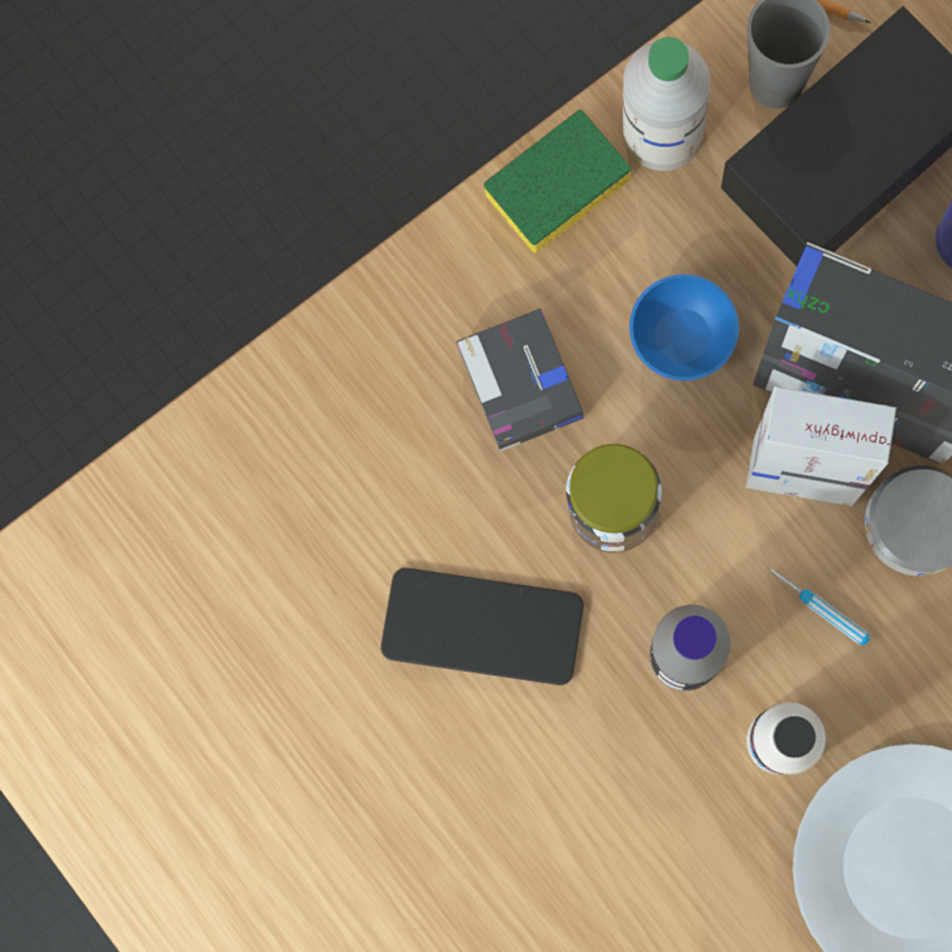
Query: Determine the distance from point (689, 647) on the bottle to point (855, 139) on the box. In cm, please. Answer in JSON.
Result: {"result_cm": 45}
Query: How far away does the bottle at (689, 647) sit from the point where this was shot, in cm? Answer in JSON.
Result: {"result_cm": 122}
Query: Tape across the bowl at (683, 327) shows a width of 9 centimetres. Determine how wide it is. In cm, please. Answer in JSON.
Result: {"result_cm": 9}
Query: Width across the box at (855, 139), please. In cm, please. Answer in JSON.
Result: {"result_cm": 11}
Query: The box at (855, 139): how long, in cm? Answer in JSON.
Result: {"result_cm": 21}
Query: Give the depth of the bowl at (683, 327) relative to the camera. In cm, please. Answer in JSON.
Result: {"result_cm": 148}
